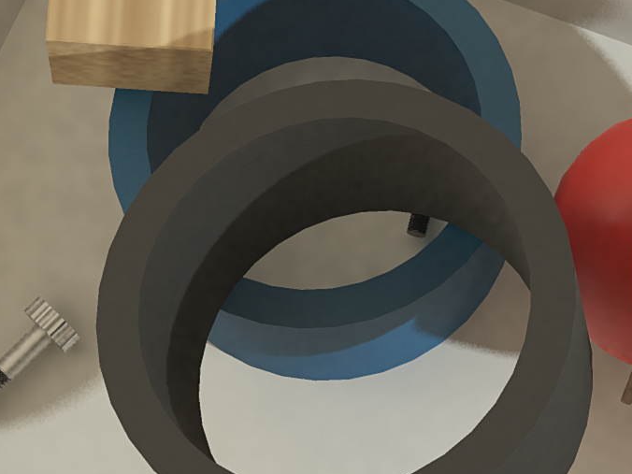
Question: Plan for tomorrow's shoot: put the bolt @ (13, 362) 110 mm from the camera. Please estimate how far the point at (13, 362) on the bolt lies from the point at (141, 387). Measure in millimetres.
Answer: 104

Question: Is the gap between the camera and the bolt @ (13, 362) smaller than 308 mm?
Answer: no

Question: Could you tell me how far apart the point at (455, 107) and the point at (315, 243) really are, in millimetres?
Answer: 108

